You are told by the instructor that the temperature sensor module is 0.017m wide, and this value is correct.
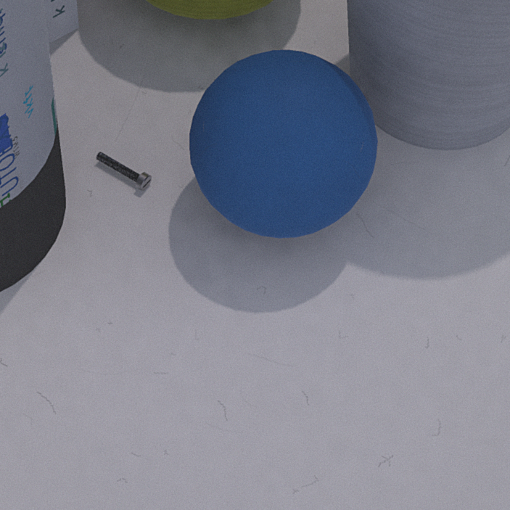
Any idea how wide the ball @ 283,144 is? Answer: 0.05m
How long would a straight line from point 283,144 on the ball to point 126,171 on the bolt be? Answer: 0.07m
